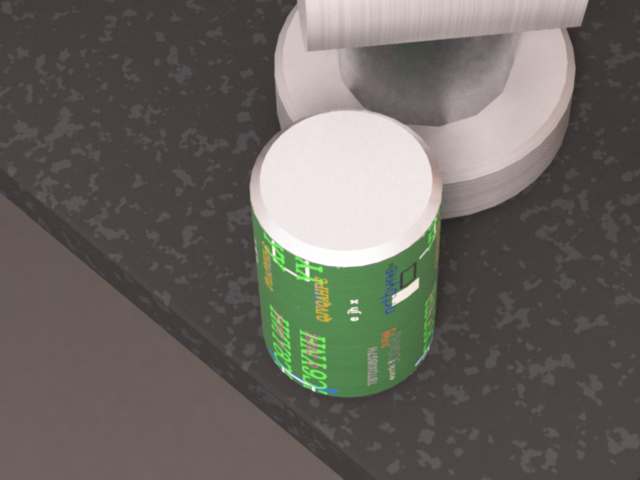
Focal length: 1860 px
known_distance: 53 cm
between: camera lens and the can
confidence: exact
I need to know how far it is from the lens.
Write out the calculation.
Distance from the camera = 53.0 cm, as given
No estimate is needed, so the answer is 53.0 cm.
